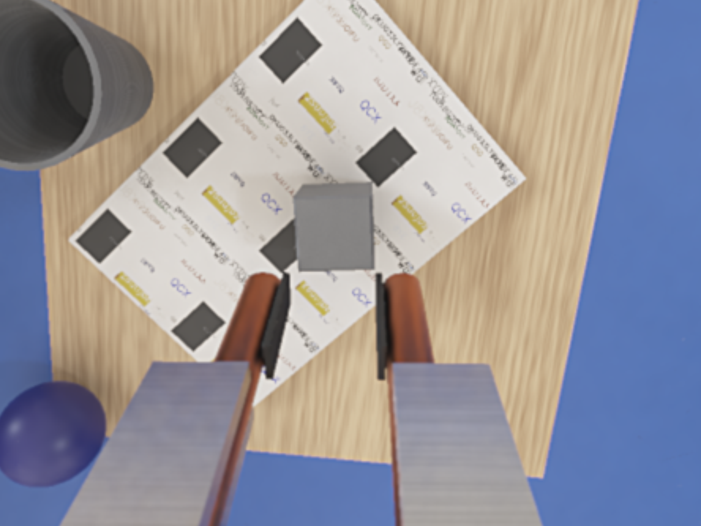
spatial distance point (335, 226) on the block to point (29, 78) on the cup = 0.165 meters
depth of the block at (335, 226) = 0.254 meters
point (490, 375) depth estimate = 0.124 meters
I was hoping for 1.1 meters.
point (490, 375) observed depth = 0.124 meters
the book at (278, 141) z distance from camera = 0.28 meters
